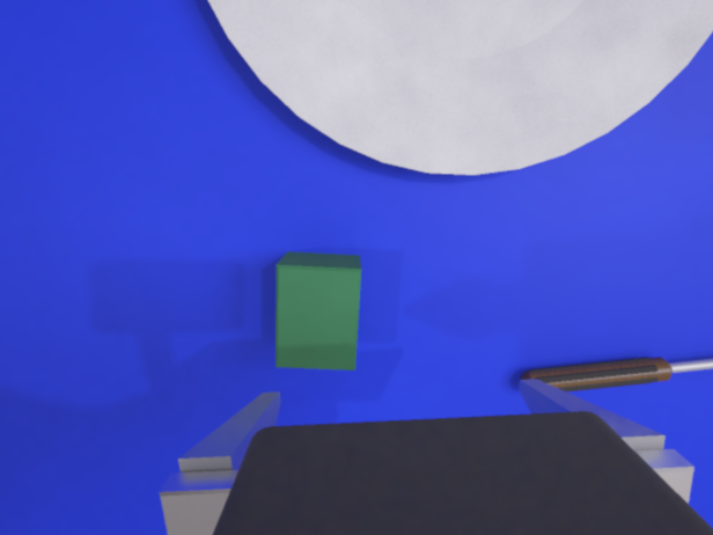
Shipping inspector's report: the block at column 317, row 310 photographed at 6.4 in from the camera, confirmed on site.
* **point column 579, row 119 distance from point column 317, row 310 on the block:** 5.3 in
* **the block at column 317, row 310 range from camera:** 6.4 in
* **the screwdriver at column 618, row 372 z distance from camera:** 7.5 in
